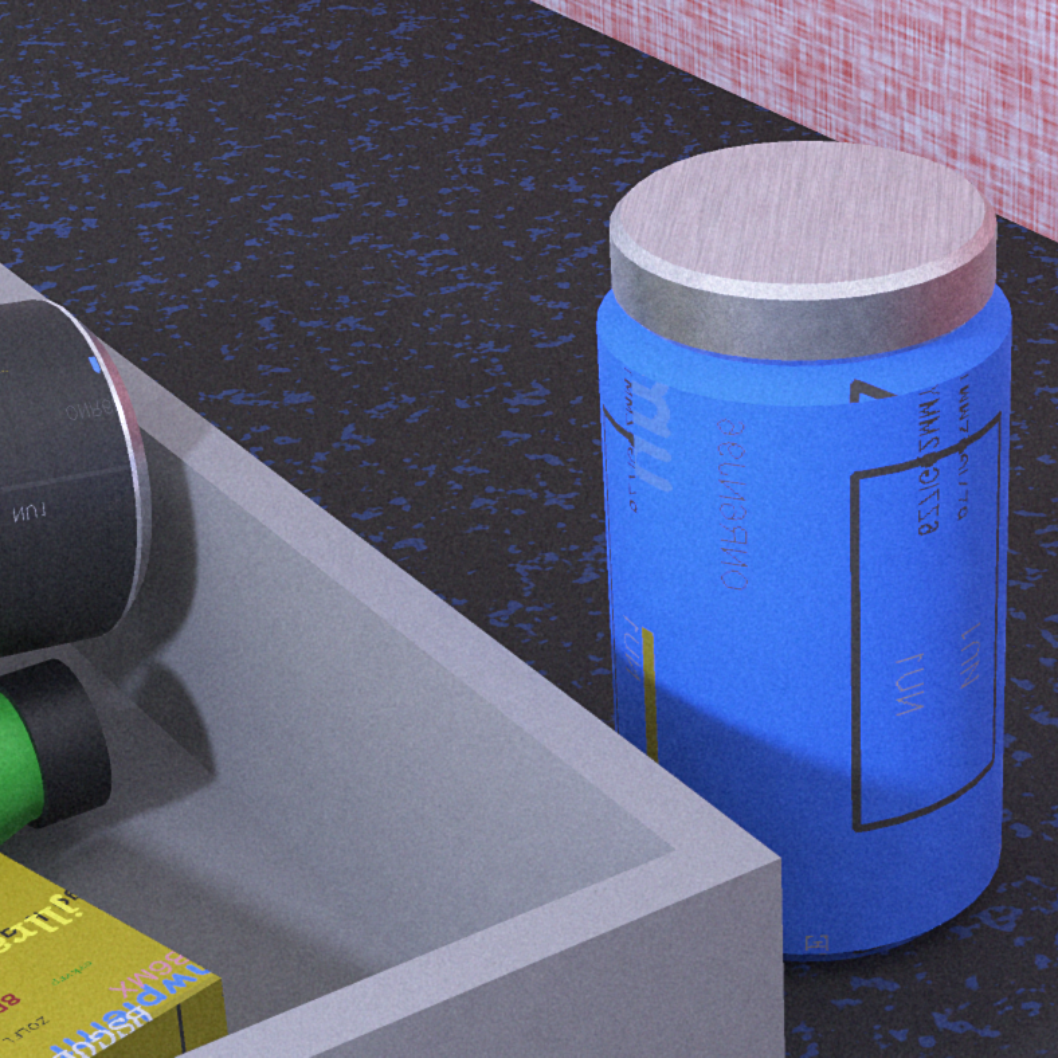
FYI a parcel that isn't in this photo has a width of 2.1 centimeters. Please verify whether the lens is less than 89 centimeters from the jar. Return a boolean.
true
